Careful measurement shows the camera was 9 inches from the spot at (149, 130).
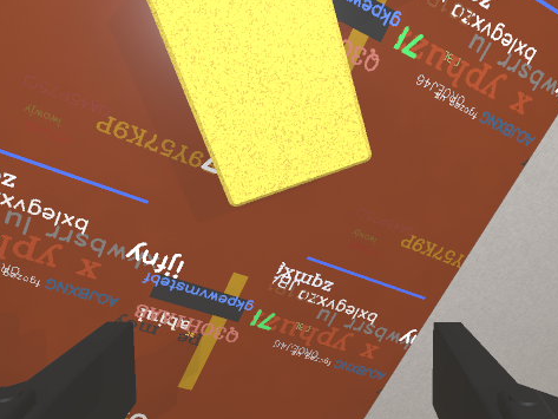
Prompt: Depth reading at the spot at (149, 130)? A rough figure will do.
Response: 9 inches

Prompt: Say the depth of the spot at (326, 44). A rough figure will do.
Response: 7 inches

